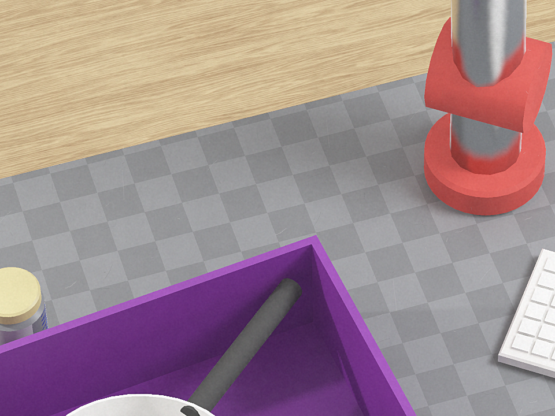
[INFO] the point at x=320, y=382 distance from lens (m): 2.92
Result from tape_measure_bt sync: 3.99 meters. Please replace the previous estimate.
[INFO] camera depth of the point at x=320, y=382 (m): 3.99
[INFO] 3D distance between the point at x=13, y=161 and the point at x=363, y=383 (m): 1.72
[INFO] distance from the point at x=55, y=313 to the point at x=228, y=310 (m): 0.25
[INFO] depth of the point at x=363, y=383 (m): 3.91
